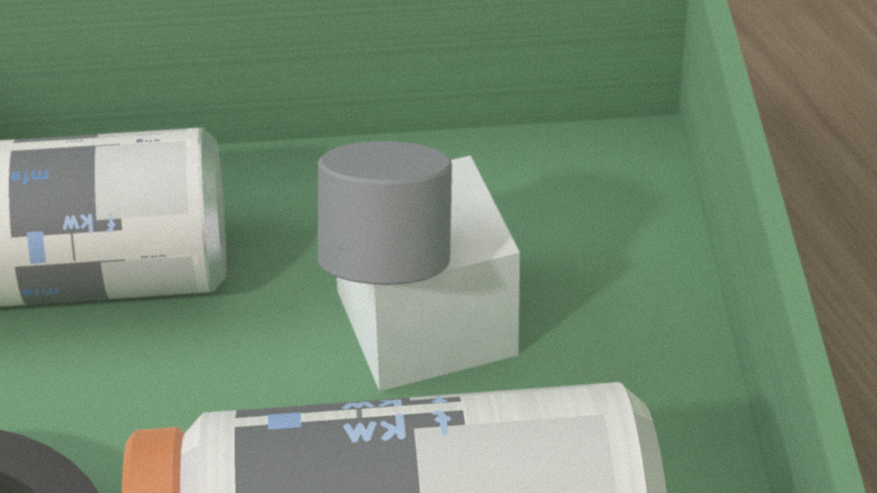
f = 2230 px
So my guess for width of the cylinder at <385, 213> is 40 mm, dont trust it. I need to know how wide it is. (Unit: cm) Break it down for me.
Distance from the camera ≈ 65.1 cm
Endpoints: (319, 212), (450, 213)
Size in the image = √((450 − 319)² + (213 − 212)²) = 131 px
Physical size = distance from the camera × size in the image / focal length = 65.1 × 131 / 2230 = 3.8 cm
